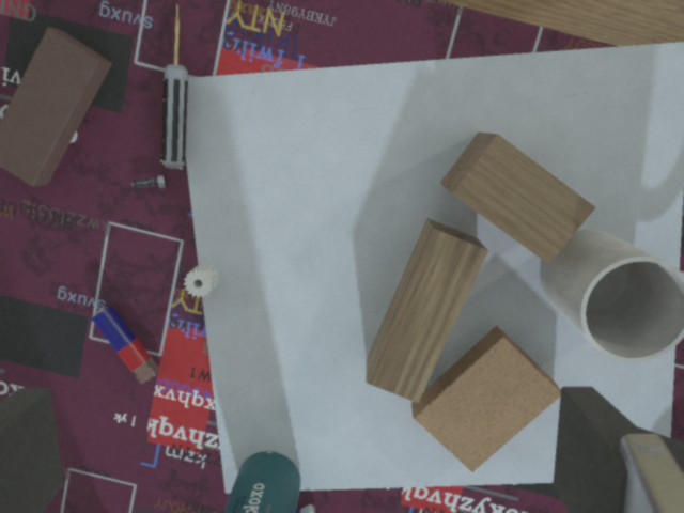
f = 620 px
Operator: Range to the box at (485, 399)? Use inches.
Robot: 18.4
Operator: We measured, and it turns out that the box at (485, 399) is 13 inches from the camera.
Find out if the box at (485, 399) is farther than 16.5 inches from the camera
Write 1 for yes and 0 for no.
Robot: 0
